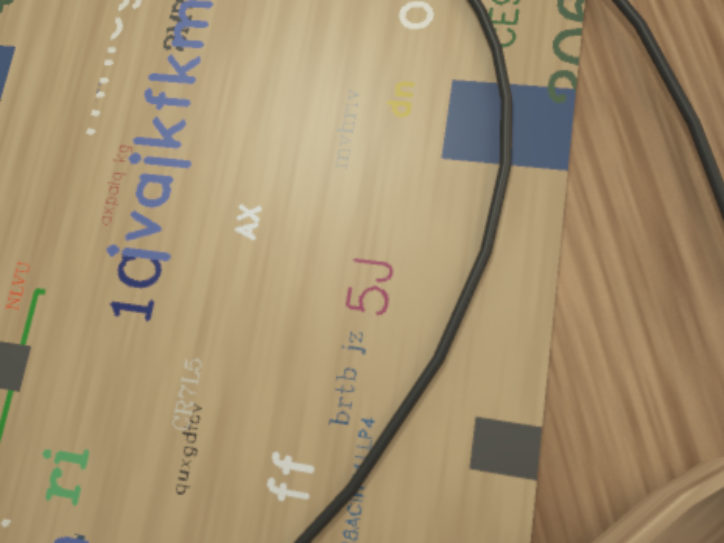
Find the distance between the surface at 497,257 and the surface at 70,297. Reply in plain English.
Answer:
As the crow flies, the surface at 497,257 to the surface at 70,297 is 11.9 cm.
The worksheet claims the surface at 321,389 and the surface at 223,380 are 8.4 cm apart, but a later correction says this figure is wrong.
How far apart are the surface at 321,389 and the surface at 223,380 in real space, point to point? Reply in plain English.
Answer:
As the crow flies, the surface at 321,389 to the surface at 223,380 is 2.7 cm.
